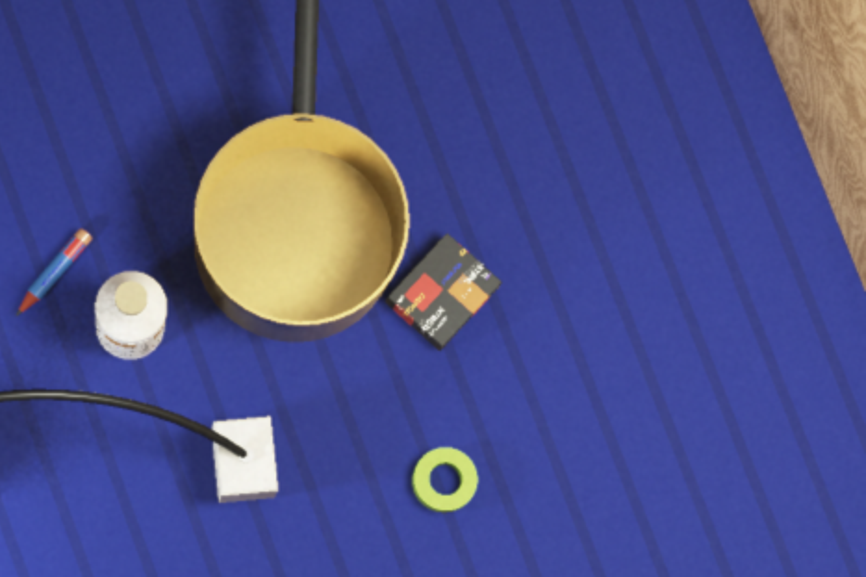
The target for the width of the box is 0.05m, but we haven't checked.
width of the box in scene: 0.09m
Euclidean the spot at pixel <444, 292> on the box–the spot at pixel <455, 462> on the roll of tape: 0.16m
